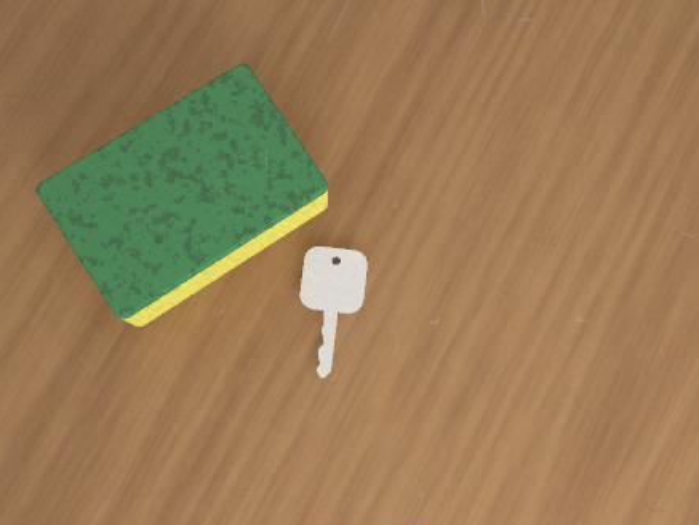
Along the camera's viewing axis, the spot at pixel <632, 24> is 0.43 metres out.
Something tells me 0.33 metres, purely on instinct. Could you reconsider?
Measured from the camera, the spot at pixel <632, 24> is 0.43 metres away.
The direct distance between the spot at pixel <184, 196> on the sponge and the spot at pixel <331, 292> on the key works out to 0.08 metres.
